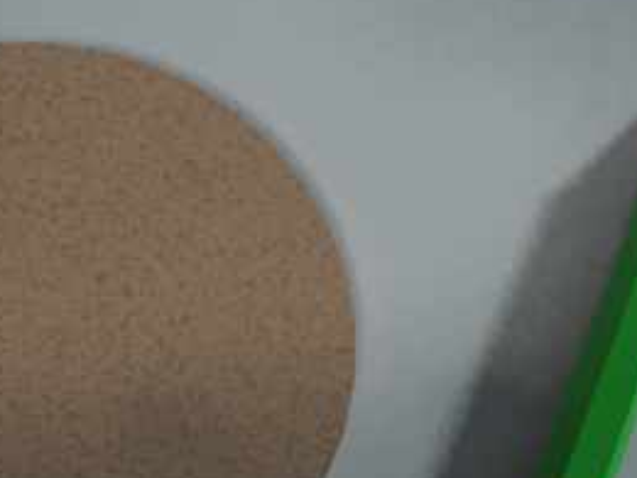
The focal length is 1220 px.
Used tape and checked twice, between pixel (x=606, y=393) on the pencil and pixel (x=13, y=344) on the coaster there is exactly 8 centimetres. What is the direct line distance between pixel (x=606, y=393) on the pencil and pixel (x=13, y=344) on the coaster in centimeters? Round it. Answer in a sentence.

You said it's 8 centimetres.

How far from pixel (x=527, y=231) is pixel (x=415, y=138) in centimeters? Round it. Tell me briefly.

Straight line: 2 centimetres.

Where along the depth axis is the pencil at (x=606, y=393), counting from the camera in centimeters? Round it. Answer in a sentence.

That's 17 centimetres.

